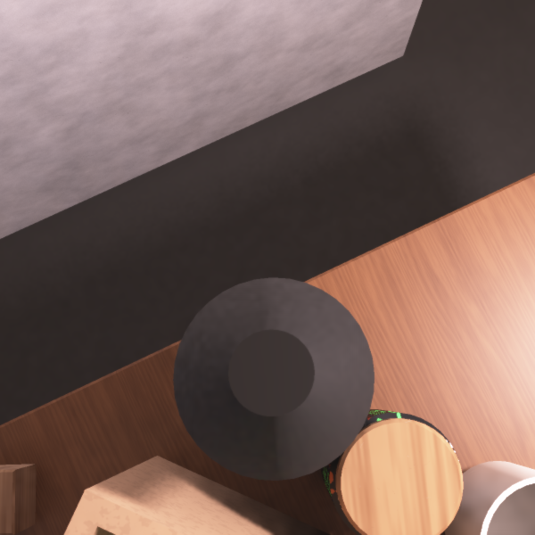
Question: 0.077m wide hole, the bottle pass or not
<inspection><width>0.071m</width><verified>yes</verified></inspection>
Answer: Yes.

